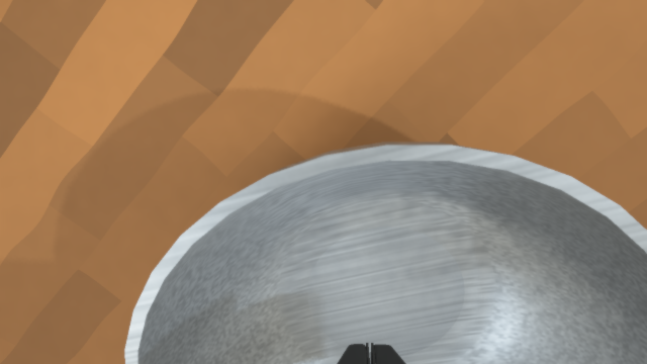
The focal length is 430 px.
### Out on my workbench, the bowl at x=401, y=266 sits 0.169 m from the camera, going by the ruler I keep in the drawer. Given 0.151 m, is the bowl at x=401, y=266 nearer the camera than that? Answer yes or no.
no

